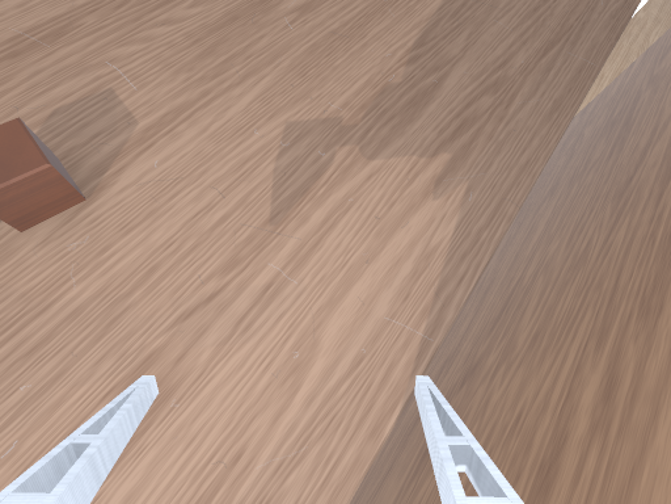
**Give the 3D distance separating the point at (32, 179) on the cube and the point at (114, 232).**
5 cm.

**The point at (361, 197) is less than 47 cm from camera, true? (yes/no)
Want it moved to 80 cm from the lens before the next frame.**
Yes.

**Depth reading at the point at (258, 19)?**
31 cm.

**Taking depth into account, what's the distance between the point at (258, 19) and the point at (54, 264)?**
26 cm.

